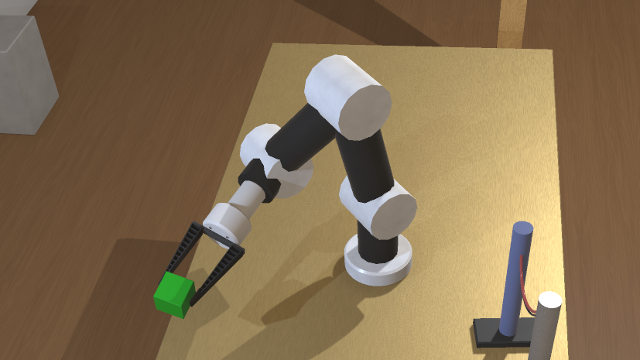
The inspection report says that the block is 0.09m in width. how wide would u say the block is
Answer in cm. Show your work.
Actual size = 9.0 cm (your figure)
No estimate is needed, so the answer is 9.0 cm.
